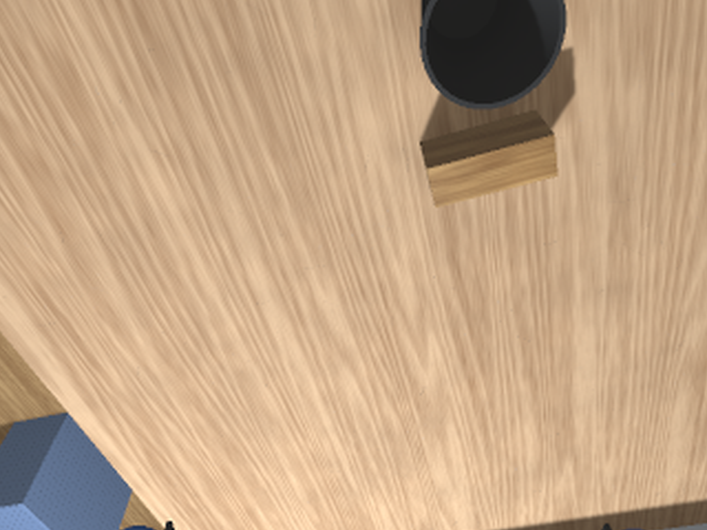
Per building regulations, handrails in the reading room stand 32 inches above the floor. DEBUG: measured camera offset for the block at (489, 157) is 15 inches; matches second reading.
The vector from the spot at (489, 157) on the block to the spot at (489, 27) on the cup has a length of 3 inches.
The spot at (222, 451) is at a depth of 24 inches.
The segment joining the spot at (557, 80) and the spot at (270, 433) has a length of 17 inches.
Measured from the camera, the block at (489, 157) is 15 inches away.
